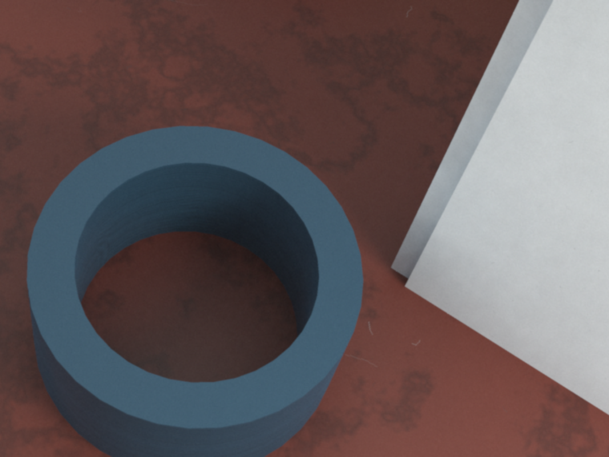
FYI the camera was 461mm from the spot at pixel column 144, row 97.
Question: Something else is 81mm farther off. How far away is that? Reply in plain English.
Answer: It works out to 542mm.

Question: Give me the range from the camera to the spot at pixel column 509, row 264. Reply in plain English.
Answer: The spot at pixel column 509, row 264 has a depth from the camera of 392mm.

